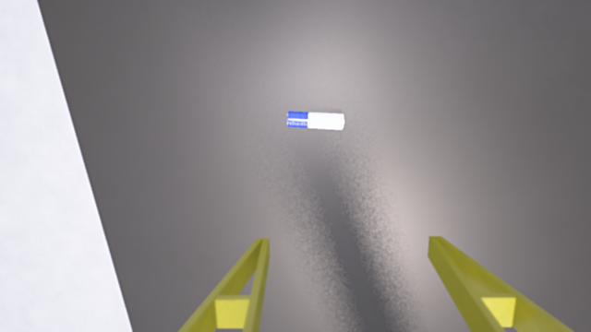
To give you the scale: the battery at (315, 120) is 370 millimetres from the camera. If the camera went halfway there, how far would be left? 185 millimetres
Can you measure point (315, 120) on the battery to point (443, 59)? approx. 126 millimetres
